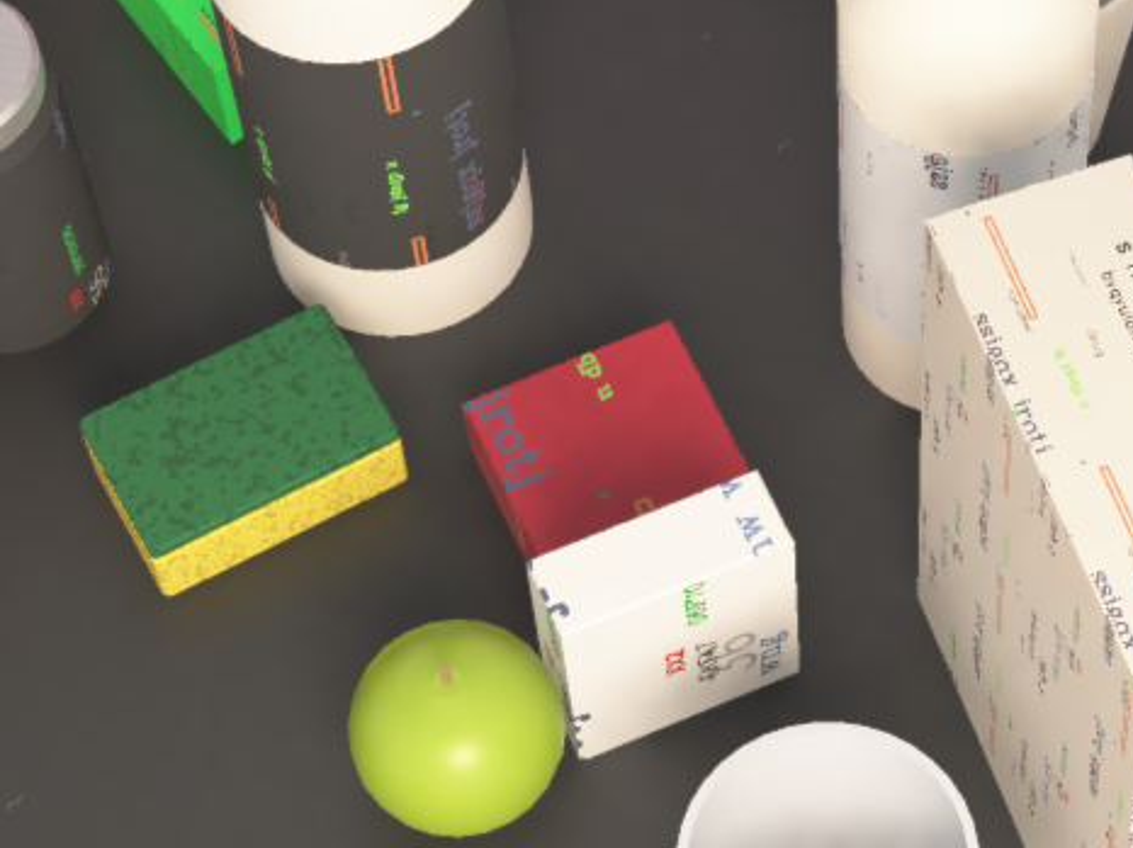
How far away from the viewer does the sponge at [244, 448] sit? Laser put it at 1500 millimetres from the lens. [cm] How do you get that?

Distance from the camera ≈ 150.0 cm (given)
Answer: 150.0 cm
